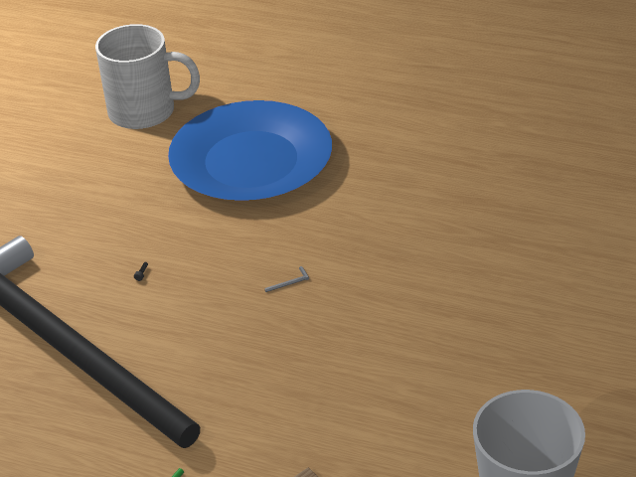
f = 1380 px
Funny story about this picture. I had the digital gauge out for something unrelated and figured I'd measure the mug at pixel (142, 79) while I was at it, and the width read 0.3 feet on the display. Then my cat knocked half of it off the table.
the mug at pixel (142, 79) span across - 0.3 feet
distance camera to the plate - 4.3 feet
